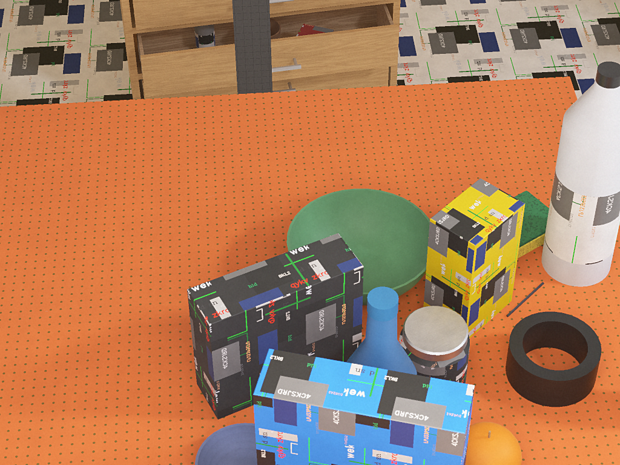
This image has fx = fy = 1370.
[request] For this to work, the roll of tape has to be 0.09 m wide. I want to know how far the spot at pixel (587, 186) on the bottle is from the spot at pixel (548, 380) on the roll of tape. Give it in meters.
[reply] 0.24
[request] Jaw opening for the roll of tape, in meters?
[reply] 0.1
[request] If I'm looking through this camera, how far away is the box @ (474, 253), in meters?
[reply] 1.56
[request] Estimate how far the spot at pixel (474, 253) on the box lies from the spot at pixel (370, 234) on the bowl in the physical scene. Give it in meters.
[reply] 0.25
